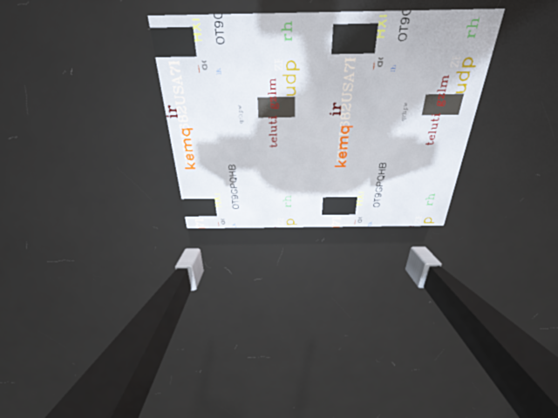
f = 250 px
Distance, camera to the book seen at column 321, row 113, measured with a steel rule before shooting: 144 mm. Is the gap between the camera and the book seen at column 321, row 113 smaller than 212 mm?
yes
